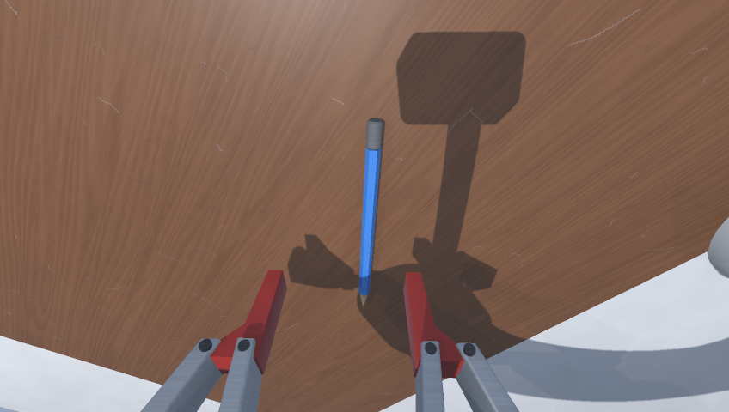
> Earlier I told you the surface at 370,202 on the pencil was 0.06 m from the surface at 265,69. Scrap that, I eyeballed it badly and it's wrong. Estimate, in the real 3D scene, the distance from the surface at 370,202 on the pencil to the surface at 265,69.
0.08 m
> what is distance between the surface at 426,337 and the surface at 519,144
0.11 m
